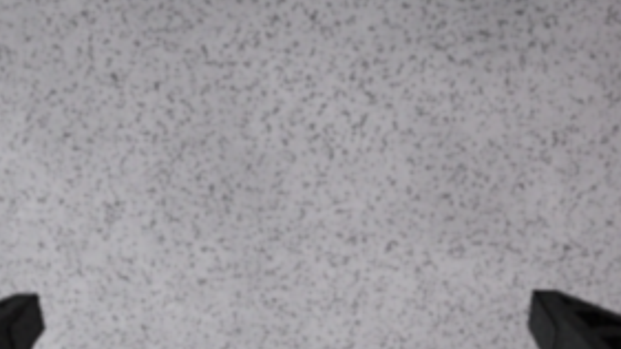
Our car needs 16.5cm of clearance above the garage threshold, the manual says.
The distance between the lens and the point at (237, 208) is 30cm.
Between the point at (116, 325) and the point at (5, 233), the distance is 7.4cm.
